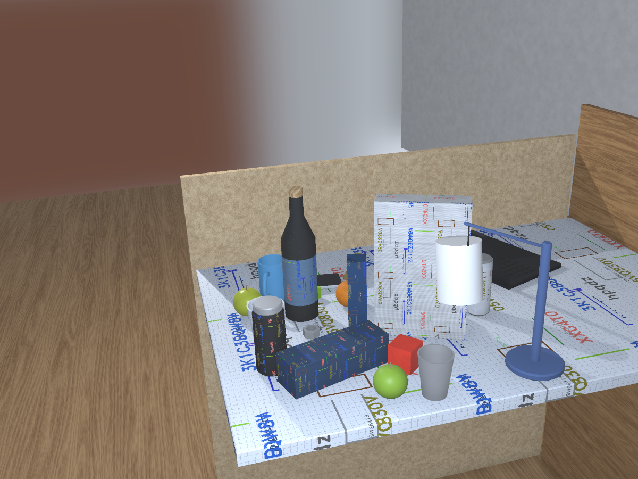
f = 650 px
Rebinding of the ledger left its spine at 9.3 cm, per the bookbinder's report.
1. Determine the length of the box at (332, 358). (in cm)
22.8 cm.
